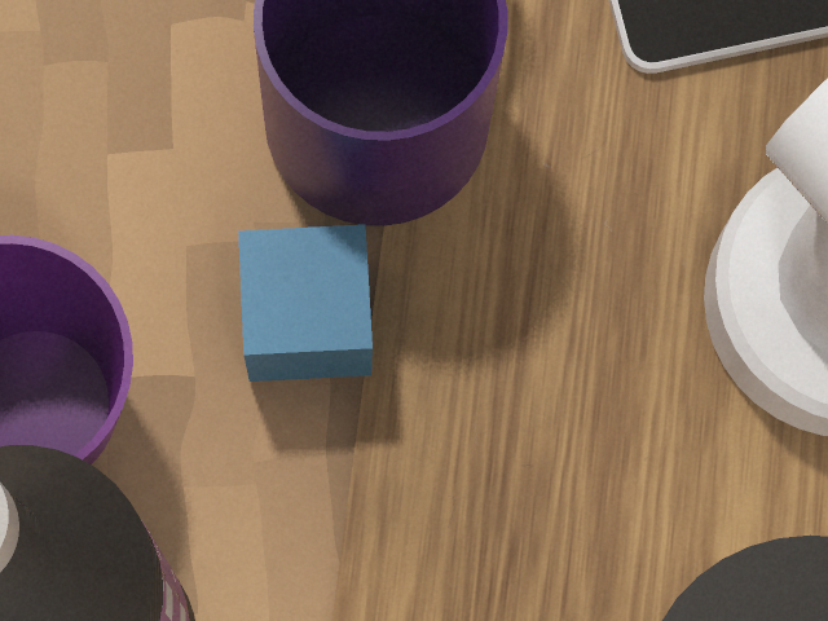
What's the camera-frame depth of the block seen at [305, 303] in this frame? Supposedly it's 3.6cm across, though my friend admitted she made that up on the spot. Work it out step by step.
True size ≈ 4.4 cm
Edge pixels: (242, 306), (369, 299)
Size in pixels = √((369 − 242)² + (306 − 299)²) = 127 px
Focal length ≈ 2220 px
Distance = focal length × true size / size in pixels = 2220 × 4.4 / 127 = 76.9 cm
